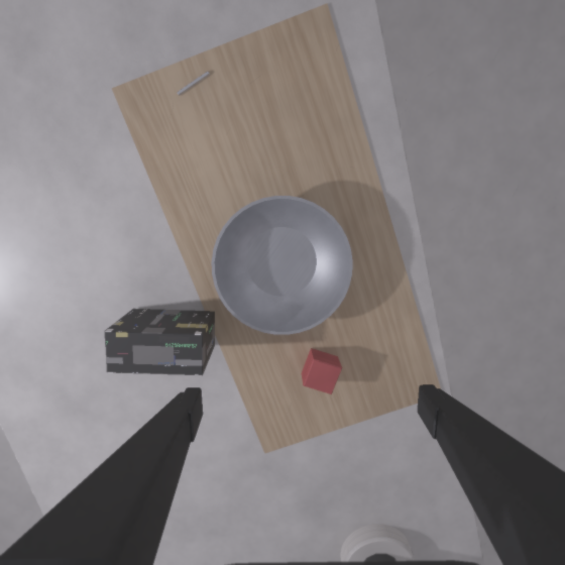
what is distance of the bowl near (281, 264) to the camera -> Roughly 413 mm from the viewpoint.
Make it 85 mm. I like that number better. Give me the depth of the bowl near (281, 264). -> 413 mm, roughly.
